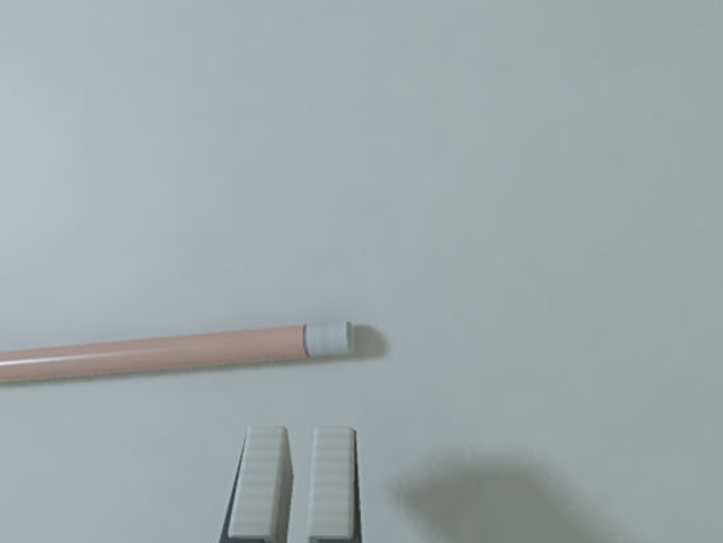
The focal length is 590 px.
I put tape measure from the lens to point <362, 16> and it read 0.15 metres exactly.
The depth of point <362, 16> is 0.15 metres.
